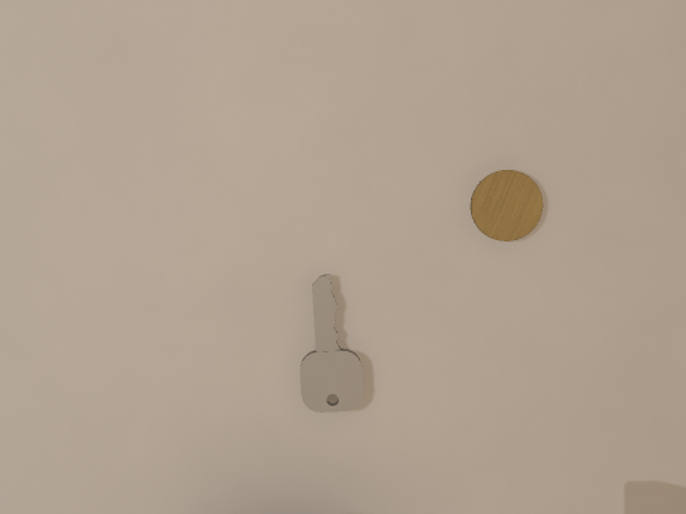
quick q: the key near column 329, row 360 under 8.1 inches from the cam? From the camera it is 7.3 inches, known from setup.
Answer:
yes
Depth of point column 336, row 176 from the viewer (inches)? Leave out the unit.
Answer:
7.2
